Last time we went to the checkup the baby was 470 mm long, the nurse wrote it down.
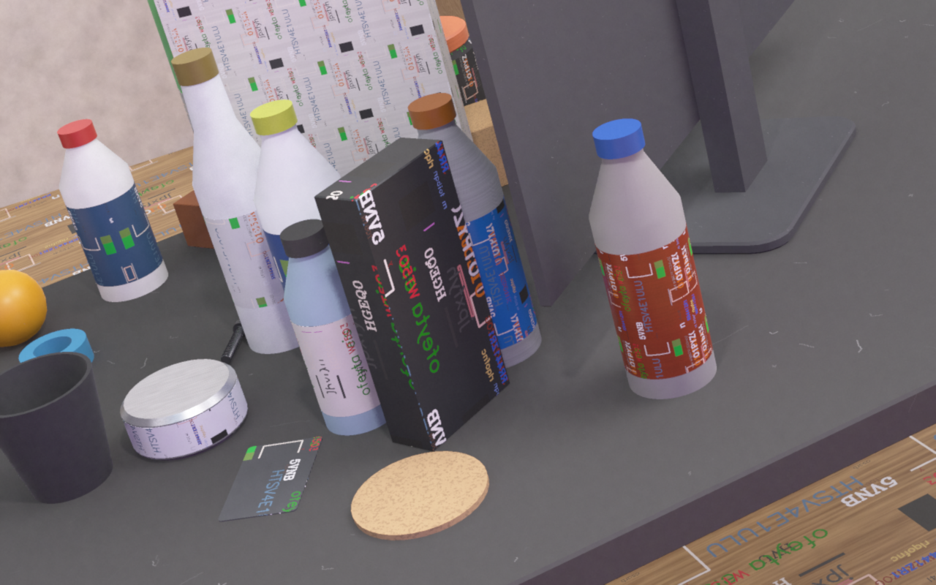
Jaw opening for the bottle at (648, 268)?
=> 57 mm
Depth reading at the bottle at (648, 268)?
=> 1028 mm
